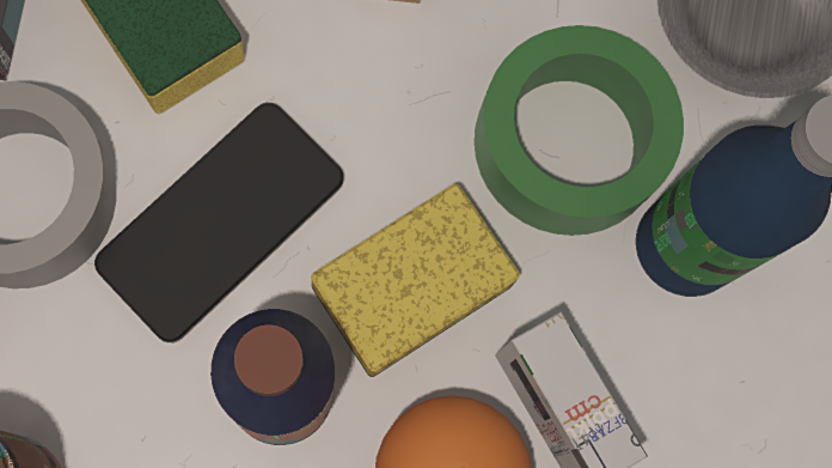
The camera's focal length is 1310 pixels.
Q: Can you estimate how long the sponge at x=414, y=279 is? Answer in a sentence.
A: It's 98mm long.
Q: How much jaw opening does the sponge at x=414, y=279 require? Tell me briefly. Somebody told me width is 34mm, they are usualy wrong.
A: Close to 64mm.
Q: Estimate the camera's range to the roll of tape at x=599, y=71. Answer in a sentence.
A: Its depth is about 743mm.
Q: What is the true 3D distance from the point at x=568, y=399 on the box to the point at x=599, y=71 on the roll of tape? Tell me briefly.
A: 195mm
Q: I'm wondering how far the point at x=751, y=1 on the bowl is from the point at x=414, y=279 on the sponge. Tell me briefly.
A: Just about 269mm.
